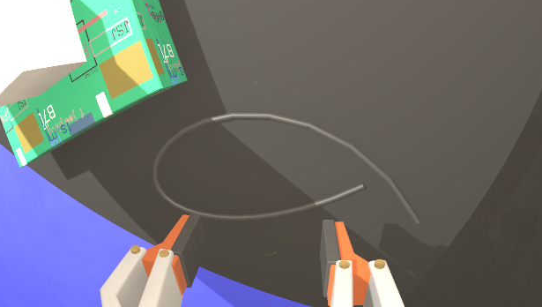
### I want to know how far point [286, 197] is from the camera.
8.5 in

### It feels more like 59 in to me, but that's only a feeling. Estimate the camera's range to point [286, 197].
8.5 in

